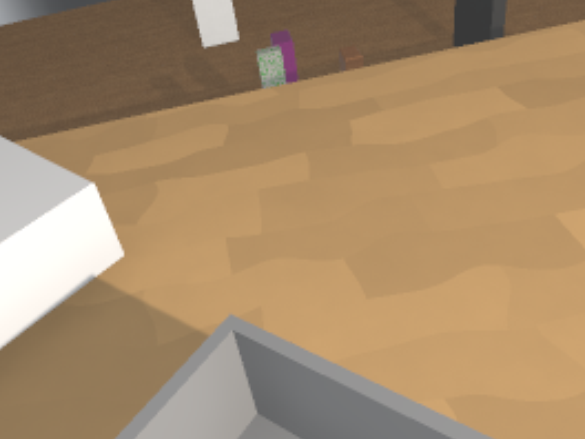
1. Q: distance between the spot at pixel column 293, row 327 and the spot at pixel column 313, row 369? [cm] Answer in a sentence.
A straight line from the spot at pixel column 293, row 327 to the spot at pixel column 313, row 369 would be 11.5 centimetres long.
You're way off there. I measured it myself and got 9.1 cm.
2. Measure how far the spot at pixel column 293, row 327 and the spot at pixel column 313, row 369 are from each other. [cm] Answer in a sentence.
As the crow flies, the spot at pixel column 293, row 327 to the spot at pixel column 313, row 369 is 9.1 centimetres.
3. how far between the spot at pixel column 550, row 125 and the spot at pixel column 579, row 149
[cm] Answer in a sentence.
In the real scene, the spot at pixel column 550, row 125 and the spot at pixel column 579, row 149 are separated by 3.2 centimetres, point to point.
